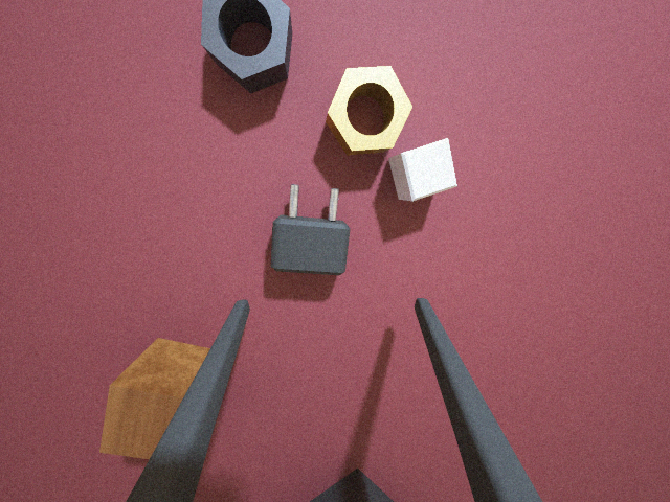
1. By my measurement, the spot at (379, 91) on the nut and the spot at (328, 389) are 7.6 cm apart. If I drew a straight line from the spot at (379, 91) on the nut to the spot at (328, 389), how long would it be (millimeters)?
76
